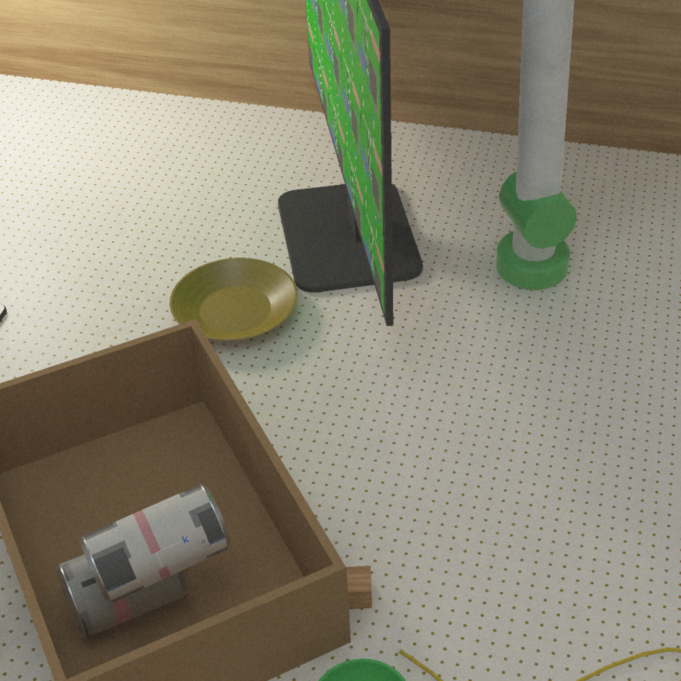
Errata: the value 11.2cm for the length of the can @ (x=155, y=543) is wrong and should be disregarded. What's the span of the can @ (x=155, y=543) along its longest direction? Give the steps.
Depth: about 106.2 cm
Edges: (91, 571), (220, 514)
Size in the image = sqrt((220 - 91)^2 + (571 - 514)^2) = 141 px
Focal length: about 1180 px
Actual size = depth * size in the image / focal length = 106.2 * 141 / 1180 = 12.7 cm
